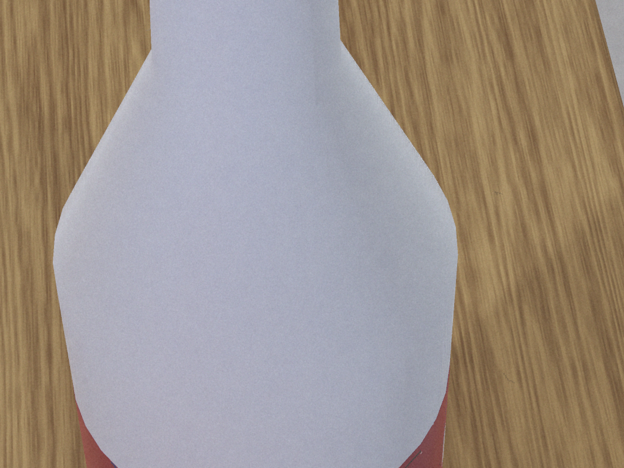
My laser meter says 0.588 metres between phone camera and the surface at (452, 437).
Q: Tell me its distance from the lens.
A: 0.588 metres
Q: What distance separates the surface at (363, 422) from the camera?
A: Approximately 0.383 metres
